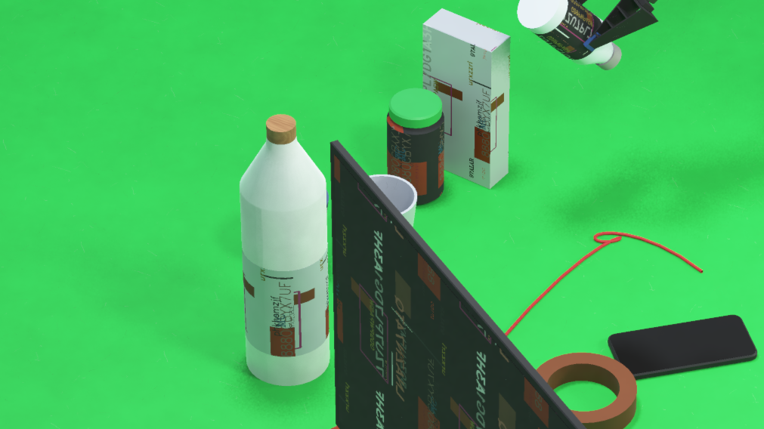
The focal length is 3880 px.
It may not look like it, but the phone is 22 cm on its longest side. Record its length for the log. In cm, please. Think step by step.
Actual span ≈ 22.0 cm (your figure)
Answer: 22.0 cm
